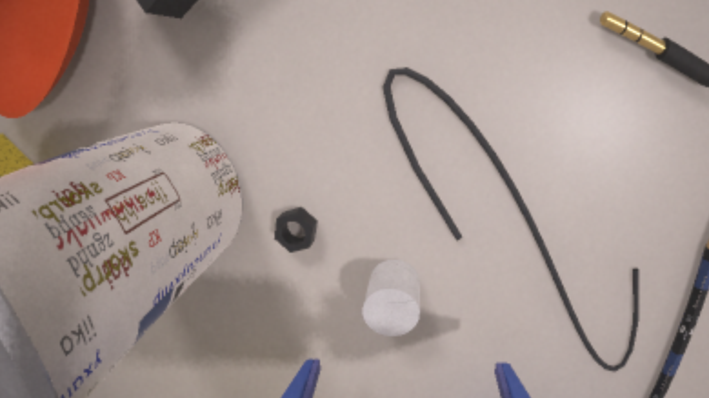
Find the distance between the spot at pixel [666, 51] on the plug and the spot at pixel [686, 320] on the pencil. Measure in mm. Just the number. 138
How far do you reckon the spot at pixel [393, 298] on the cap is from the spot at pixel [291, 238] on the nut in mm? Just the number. 52
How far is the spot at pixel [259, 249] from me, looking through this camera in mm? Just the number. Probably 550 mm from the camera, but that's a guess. 178
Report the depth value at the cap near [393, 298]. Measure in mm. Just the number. 146
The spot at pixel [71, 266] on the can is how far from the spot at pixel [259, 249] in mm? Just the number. 105
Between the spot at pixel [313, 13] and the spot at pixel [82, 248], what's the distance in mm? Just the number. 115
